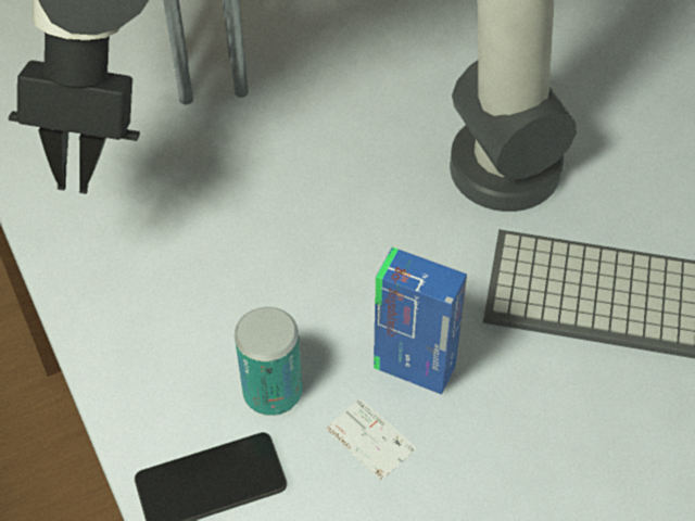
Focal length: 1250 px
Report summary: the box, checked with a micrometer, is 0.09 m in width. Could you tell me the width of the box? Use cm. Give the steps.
Actual size ≈ 9.0 cm (given)
No estimate is needed, so the answer is 9.0 cm.
